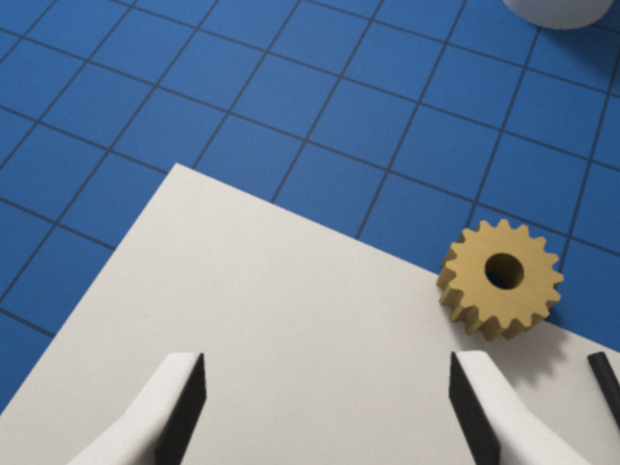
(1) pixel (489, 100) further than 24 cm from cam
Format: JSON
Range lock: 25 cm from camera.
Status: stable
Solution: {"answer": true}
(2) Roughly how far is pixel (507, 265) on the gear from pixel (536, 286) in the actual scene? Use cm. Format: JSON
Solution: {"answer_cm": 1.6}
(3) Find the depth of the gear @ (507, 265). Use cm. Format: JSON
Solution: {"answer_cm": 20}
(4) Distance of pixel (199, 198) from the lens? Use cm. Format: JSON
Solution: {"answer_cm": 23.4}
